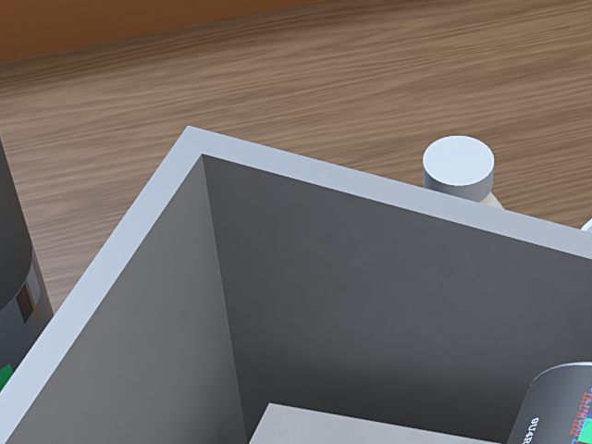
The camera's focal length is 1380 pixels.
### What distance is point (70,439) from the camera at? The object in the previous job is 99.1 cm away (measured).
roughly 50.4 cm

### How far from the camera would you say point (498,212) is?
roughly 51.5 cm

